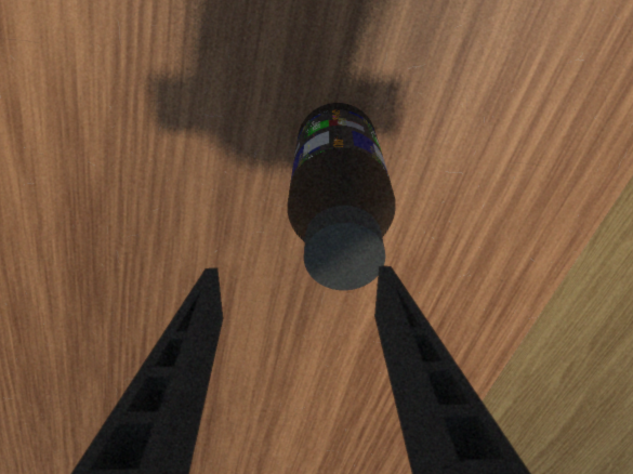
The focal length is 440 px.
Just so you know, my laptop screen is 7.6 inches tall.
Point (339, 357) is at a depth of 14.3 inches.
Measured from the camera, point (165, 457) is 2.5 inches away.
